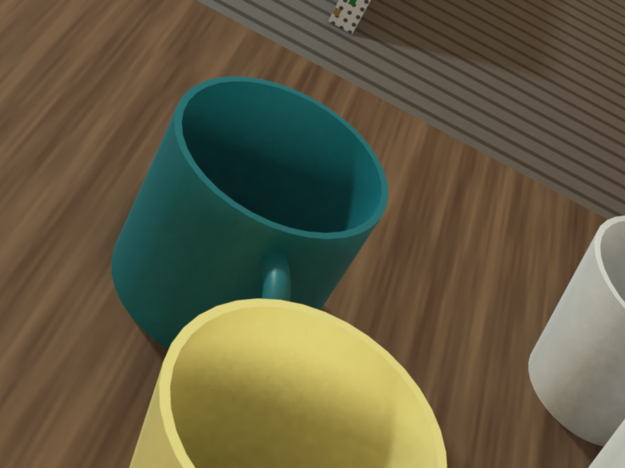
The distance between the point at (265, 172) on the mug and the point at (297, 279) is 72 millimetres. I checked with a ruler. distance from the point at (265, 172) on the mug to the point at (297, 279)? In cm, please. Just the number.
7.2
